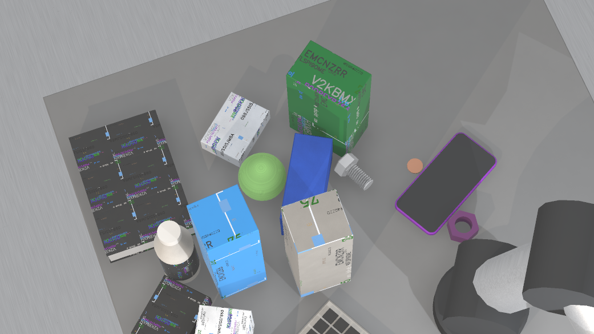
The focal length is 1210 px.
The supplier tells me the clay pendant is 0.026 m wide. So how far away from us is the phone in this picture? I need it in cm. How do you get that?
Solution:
True size ≈ 7.1 cm
Opposite edges: (427, 166), (464, 200)
Apparent size = √((464 − 427)² + (200 − 166)²) = 50 px
Distance = focal length × true size ÷ apparent size = 1210 × 7.1 ÷ 50 = 171.8 cm
